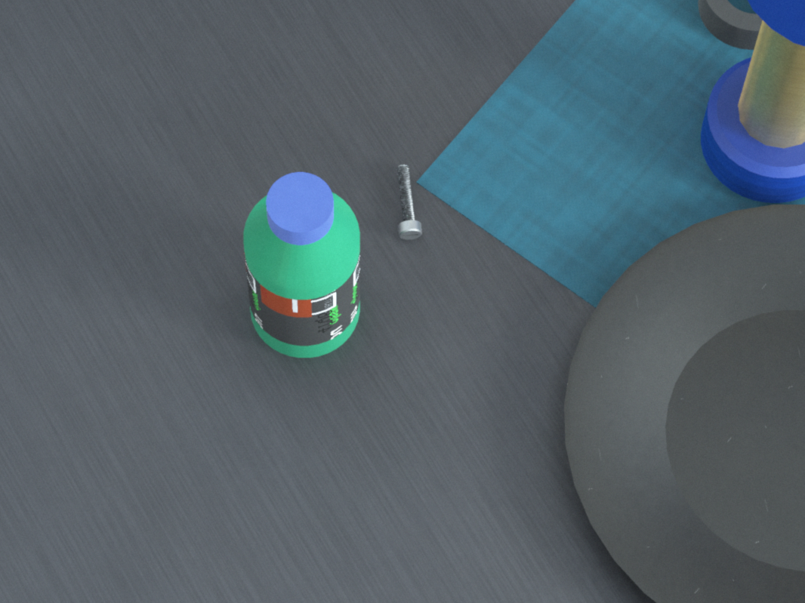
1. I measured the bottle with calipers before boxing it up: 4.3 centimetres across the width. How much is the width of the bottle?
4.3 centimetres wide.
